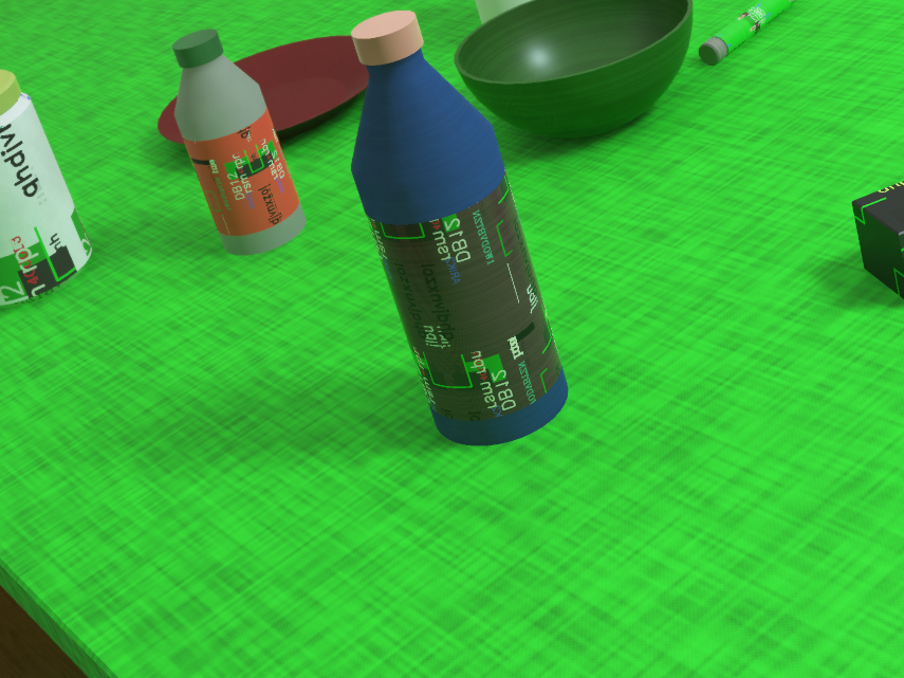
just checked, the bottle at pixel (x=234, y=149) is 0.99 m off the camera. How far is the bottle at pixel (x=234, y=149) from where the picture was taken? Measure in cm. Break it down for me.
Depth ≈ 99.0 cm, as given
No estimate is needed, so the answer is 99.0 cm.
